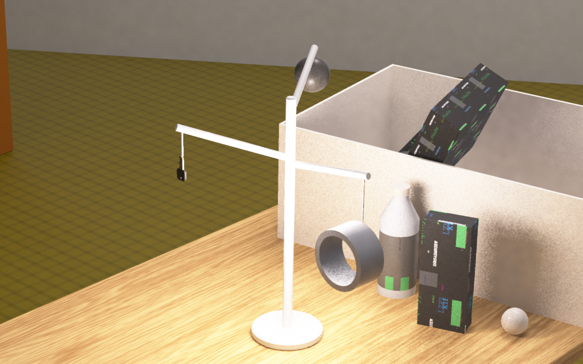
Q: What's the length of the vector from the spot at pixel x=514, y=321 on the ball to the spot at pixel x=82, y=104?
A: Around 2.97 m, point to point.
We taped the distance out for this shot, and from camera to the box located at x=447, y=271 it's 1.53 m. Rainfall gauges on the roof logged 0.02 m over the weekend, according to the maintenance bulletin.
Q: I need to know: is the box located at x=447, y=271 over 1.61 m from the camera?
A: no
